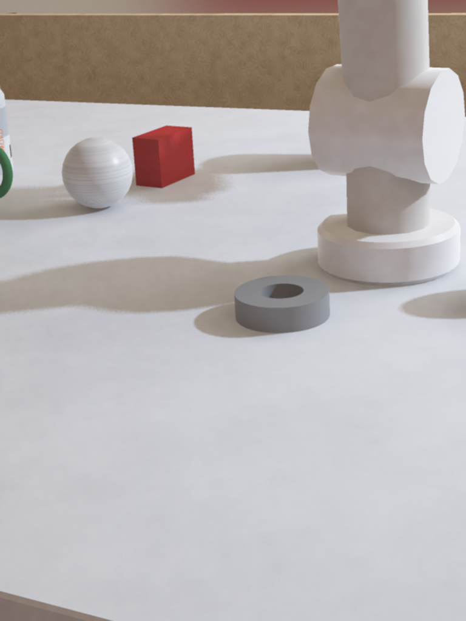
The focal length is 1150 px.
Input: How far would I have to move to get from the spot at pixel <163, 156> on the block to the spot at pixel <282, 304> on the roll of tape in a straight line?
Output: 43 centimeters
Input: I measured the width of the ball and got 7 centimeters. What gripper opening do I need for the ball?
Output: 7 centimeters
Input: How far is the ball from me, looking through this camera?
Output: 113 centimeters
